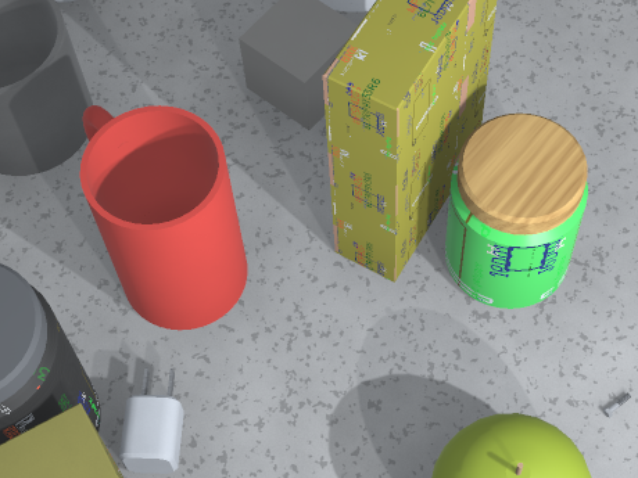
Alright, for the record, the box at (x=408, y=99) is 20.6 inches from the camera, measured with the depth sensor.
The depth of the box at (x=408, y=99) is 20.6 inches.
